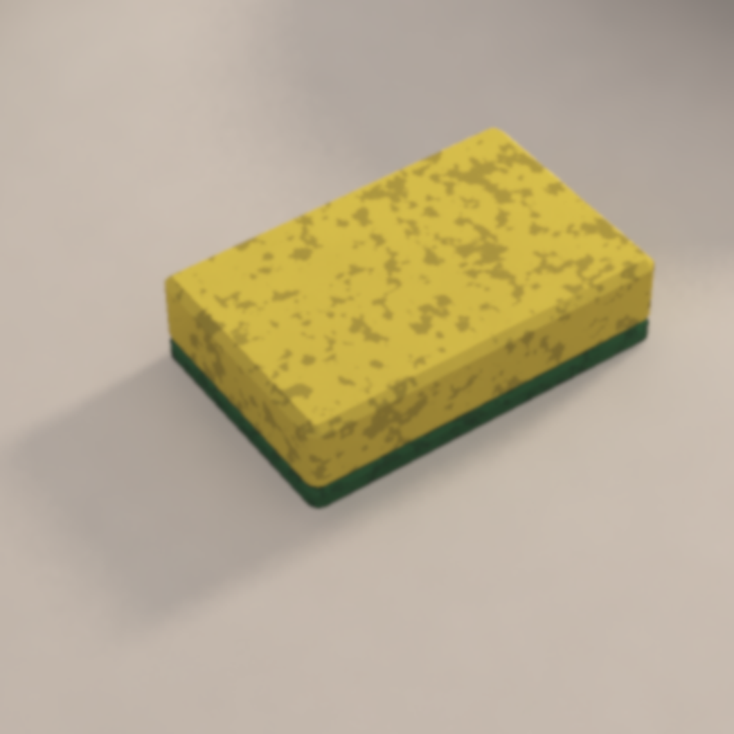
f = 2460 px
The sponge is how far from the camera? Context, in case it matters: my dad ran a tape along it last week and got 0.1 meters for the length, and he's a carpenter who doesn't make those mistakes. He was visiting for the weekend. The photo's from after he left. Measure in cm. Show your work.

Real size ≈ 10.0 cm (from the question)
Opposite edges: (218, 407), (594, 210)
Apparent size = √((594 - 218)² + (407 - 210)²) = 424 px
Depth = focal length × real size / apparent size = 2460 × 10.0 / 424 = 58.0 cm
